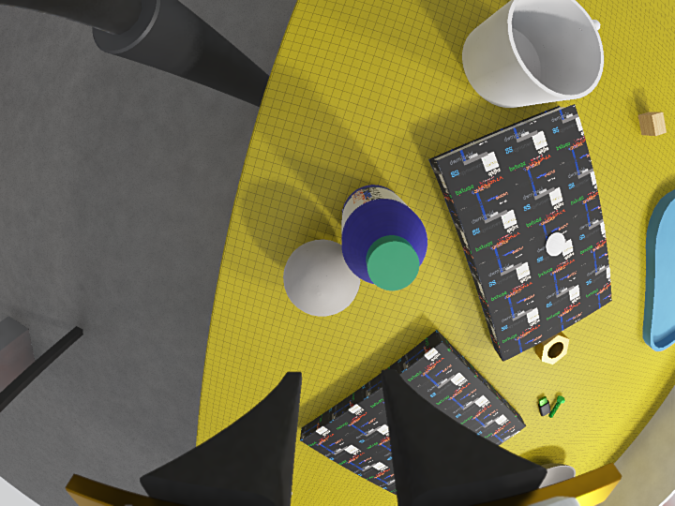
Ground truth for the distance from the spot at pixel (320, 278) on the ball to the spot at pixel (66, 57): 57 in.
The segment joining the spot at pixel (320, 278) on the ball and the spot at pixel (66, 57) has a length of 57 in.
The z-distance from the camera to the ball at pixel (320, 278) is 11 in.
